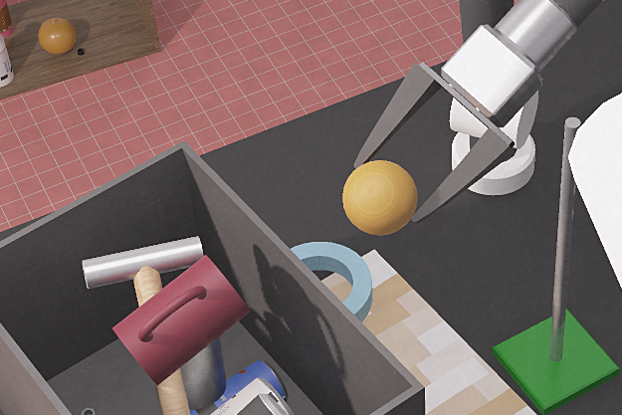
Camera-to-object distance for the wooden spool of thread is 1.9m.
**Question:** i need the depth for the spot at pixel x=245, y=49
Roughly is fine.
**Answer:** 3.1m

